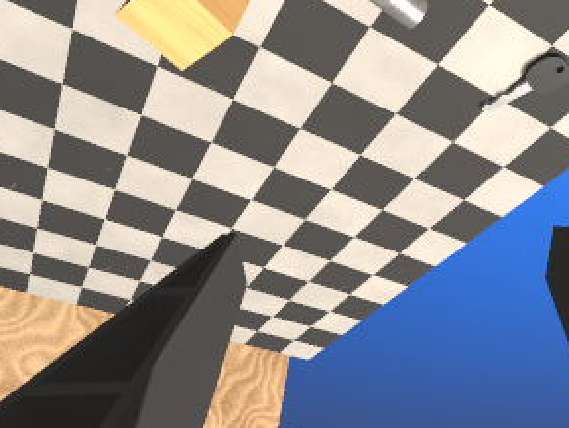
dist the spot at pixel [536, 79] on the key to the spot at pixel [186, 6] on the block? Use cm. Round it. 16 centimeters
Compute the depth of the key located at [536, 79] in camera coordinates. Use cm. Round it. 20 centimeters
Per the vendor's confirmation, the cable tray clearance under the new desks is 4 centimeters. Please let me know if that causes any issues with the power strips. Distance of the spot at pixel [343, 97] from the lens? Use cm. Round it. 24 centimeters
